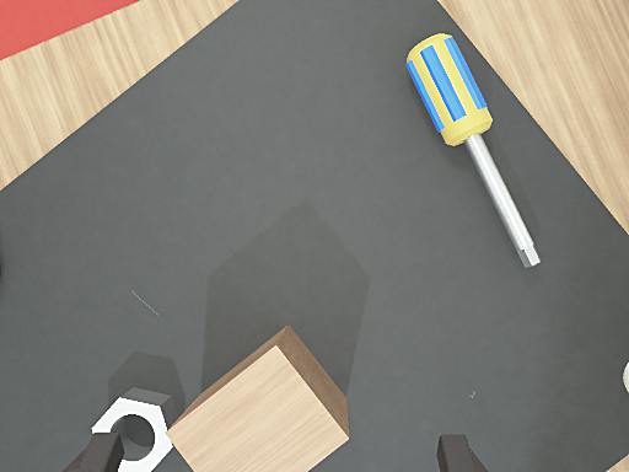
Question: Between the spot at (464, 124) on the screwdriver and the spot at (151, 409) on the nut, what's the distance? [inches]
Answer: 8.7 inches.

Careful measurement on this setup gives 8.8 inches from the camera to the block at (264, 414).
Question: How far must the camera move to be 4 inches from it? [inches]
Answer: 4.8 inches.

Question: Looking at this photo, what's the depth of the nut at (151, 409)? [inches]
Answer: 10.5 inches.

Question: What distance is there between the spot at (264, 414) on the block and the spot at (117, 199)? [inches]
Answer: 5.8 inches.

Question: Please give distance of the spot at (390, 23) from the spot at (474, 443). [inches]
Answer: 9.1 inches.

